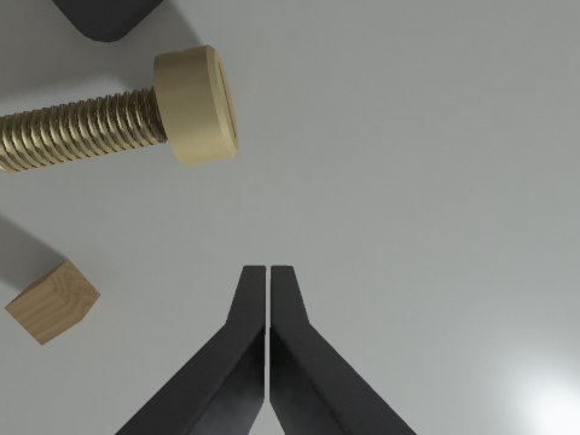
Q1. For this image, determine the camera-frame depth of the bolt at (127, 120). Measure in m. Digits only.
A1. 0.144

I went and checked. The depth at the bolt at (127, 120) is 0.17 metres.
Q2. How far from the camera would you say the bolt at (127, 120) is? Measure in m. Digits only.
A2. 0.17

